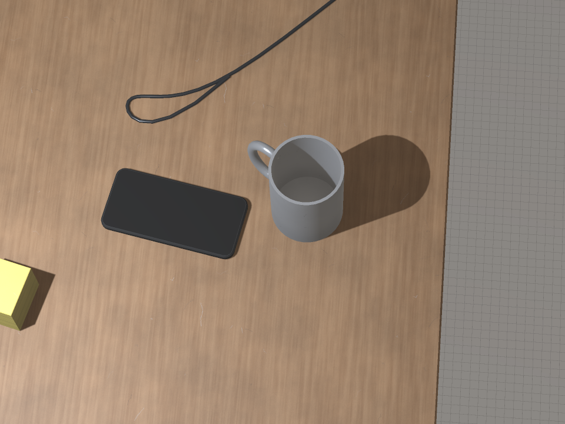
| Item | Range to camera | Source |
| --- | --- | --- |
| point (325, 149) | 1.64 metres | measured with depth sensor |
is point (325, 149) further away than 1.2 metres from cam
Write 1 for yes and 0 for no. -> 1
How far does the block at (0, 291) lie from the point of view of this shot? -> 1.63 metres
